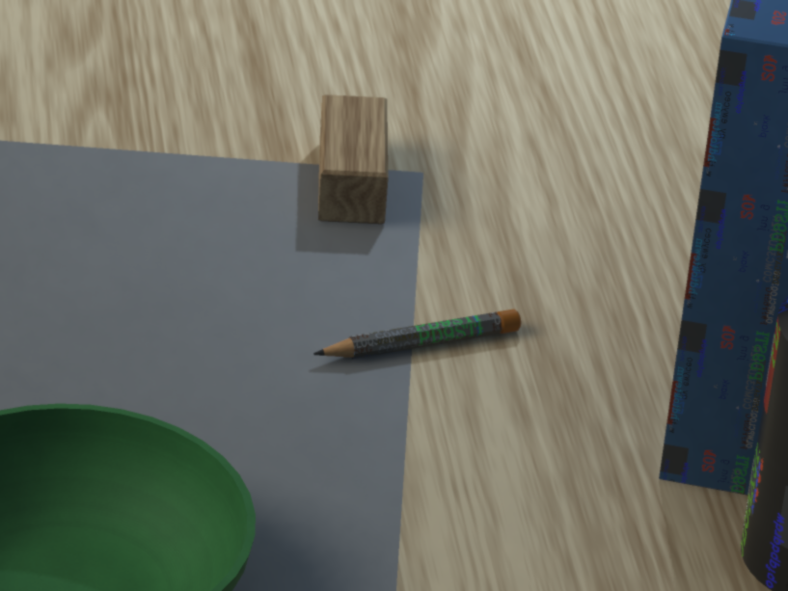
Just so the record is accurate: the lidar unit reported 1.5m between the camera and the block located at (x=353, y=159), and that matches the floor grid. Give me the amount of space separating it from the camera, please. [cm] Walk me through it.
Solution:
Distance from the camera ~ 150.0 cm (given)
No estimate is needed, so the answer is 150.0 cm.
